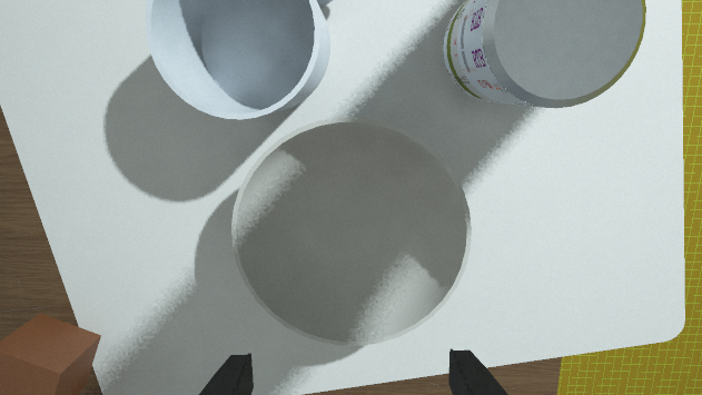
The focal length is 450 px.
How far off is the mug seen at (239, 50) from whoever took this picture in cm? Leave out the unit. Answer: 30.9
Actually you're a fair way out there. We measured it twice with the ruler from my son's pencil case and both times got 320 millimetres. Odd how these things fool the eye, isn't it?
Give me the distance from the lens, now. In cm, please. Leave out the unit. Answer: 32
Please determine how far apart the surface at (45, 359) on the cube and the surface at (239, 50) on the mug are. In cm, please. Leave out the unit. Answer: 27
